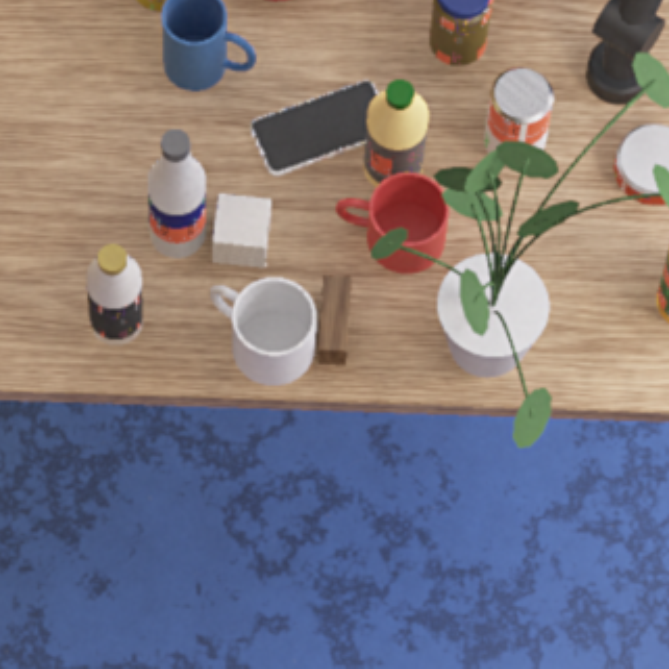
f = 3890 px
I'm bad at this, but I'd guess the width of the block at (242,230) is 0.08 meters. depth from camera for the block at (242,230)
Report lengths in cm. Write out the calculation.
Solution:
Real size ≈ 5.5 cm
Opposite edges: (216, 227), (268, 233)
Apparent size = √((268 − 216)² + (233 − 227)²) = 52 px
Distance = focal length × real size / apparent size = 3890 × 5.5 / 52 = 411.4 cm
